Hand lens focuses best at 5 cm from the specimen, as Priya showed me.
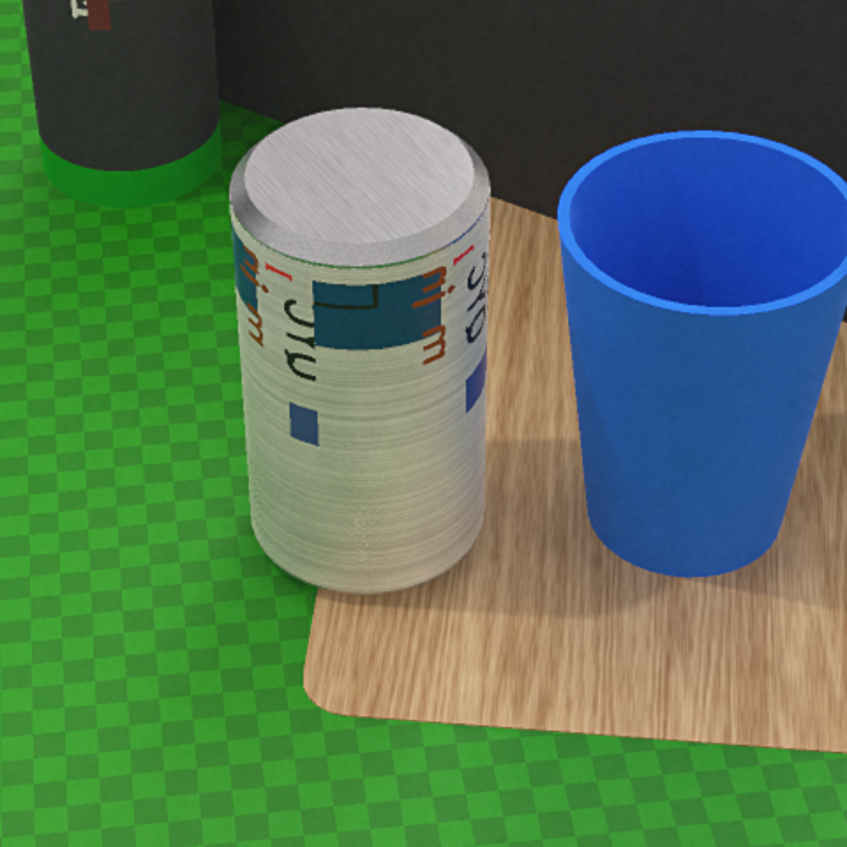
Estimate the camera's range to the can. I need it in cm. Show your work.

True size ≈ 6.4 cm
Edge pixels: (240, 351), (486, 351)
Size in pixels = 486 − 240 = 246 px
Focal length ≈ 2480 px
Depth = focal length × true size ÷ size in pixels = 2480 × 6.4 ÷ 246 = 64.5 cm
